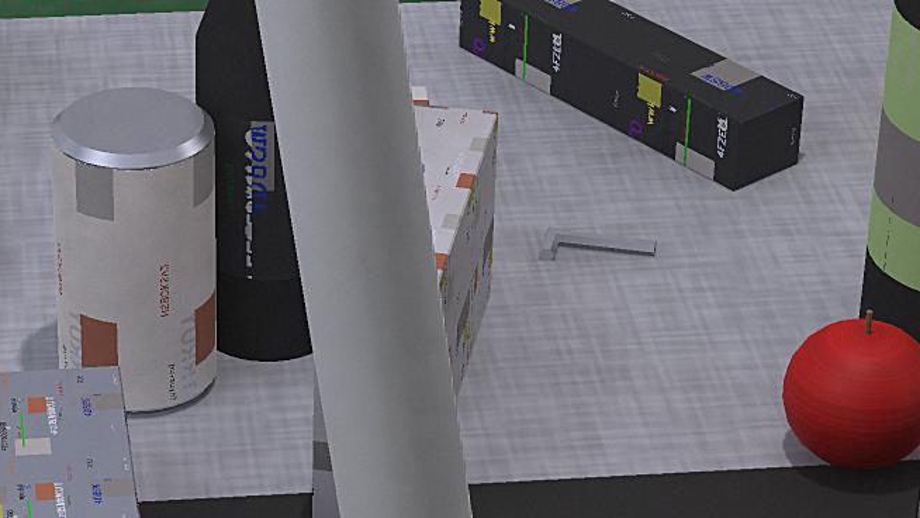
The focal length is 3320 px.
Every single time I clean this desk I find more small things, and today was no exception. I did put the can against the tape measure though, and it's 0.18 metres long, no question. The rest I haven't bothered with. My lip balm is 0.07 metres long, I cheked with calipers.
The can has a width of 0.09 metres.
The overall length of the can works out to 0.18 metres.
